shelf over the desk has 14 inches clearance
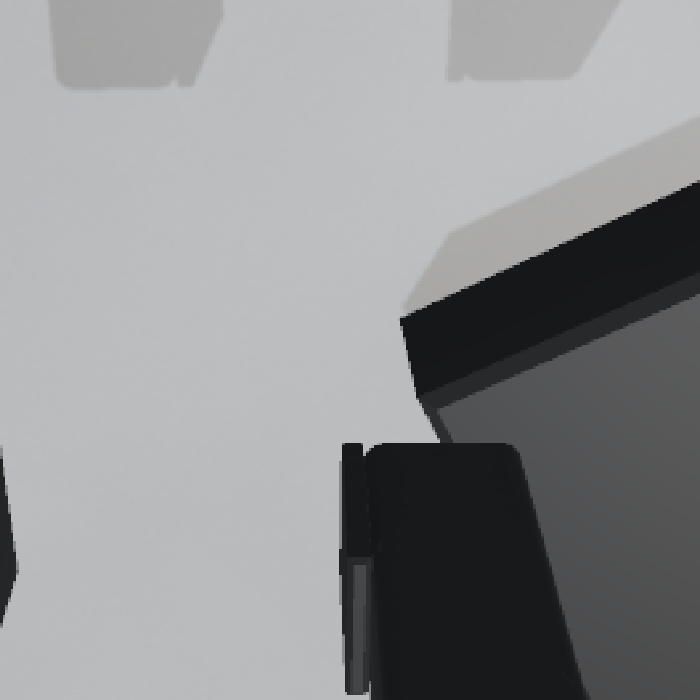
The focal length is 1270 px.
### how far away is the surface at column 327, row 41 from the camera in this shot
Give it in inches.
approx. 5.2 inches

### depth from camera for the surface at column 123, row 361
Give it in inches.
approx. 5.9 inches

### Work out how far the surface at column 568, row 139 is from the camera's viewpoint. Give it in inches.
approx. 5.5 inches

